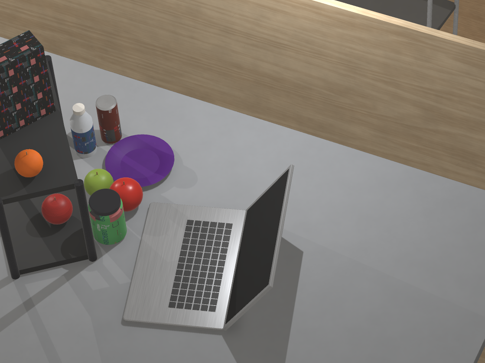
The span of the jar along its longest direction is 0.14 meters.
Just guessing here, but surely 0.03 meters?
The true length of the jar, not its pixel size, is 0.14 meters.
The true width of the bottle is 0.05 meters.
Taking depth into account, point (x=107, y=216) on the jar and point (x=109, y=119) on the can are 0.32 meters apart.
